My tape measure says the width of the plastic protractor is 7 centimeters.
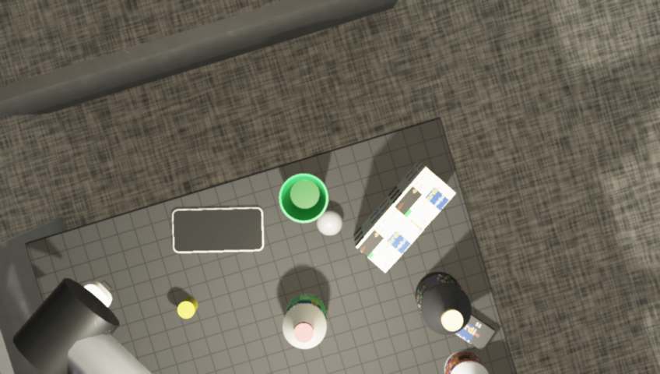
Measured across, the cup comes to 8 centimeters.
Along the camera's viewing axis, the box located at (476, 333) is 255 centimeters out.
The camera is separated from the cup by 256 centimeters.
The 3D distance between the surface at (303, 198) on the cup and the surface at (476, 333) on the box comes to 36 centimeters.
